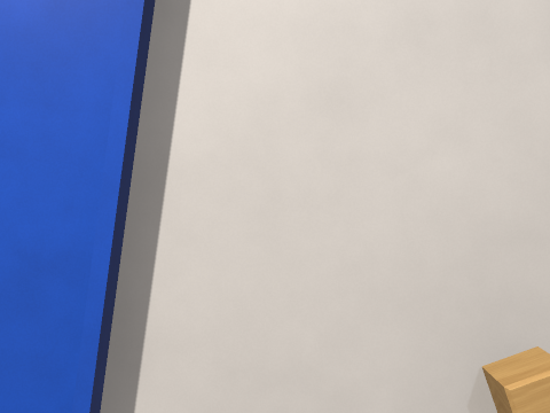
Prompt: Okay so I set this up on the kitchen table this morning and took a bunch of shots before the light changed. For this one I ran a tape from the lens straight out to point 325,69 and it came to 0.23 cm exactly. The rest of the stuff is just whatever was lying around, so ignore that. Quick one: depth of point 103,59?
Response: About 0.229 m

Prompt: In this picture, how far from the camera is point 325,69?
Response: 0.23 cm can't be right. It looks like about 0.232 m.

